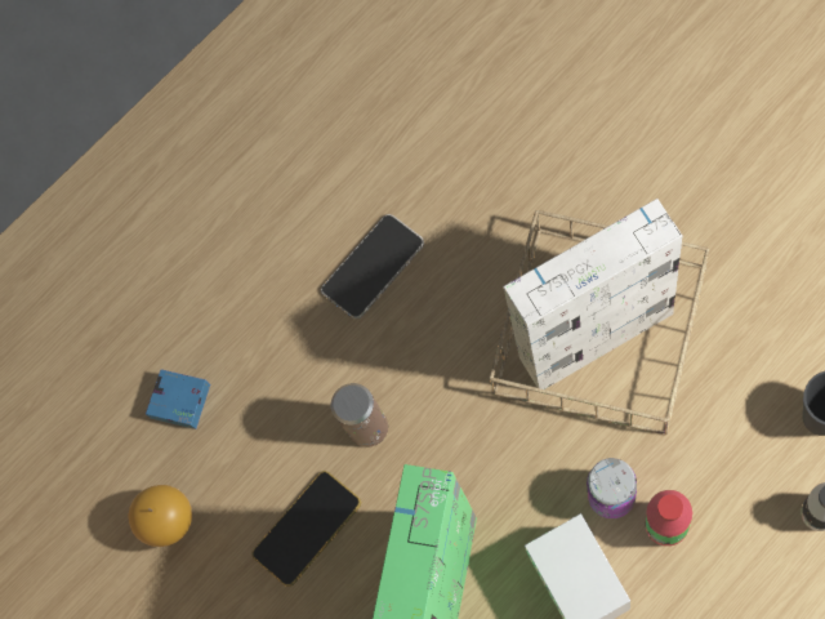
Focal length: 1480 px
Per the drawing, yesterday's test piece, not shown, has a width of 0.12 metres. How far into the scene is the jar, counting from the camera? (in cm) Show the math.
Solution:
Physical size ≈ 6.0 cm
Edges: (587, 488), (636, 488)
Apparent size = 636 - 587 = 49 px
Distance = focal length * physical size / apparent size = 1480 * 6.0 / 49 = 181.2 cm
